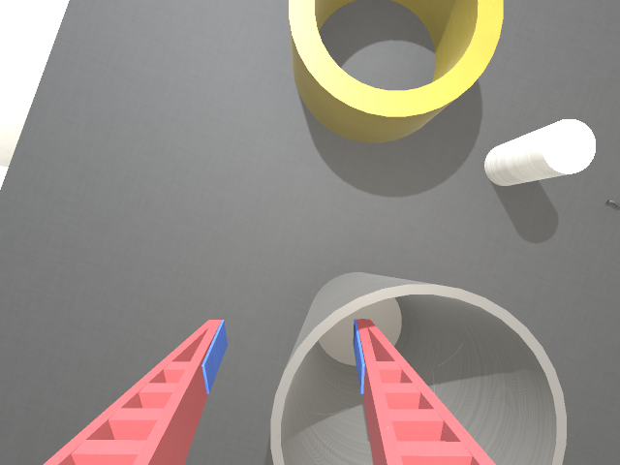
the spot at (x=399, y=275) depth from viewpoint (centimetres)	20
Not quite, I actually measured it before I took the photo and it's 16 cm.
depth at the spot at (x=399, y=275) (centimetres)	16
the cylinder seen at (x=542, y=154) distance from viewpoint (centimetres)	12.2
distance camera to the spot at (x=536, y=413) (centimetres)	8
